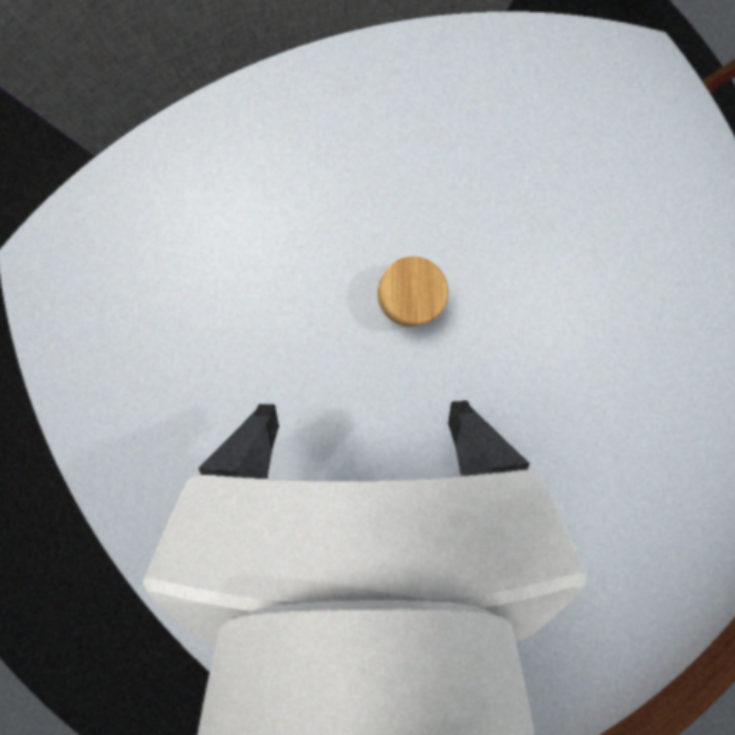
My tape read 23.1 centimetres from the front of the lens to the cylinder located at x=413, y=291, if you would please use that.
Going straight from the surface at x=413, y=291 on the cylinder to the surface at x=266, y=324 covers 11.2 centimetres.
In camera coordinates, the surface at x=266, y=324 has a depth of 25.2 centimetres.
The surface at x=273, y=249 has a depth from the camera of 24.8 centimetres.
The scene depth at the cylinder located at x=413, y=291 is 23.1 centimetres.
